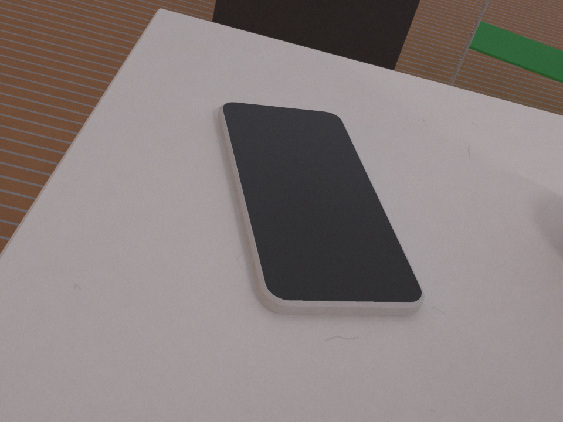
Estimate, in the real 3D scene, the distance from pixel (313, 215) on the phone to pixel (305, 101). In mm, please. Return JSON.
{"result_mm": 129}
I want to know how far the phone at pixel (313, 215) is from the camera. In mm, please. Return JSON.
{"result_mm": 338}
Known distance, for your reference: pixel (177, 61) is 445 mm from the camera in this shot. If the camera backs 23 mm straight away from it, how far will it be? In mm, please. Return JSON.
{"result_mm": 468}
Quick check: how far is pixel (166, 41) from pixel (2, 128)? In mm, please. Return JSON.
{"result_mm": 1382}
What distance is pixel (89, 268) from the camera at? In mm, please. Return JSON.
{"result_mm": 288}
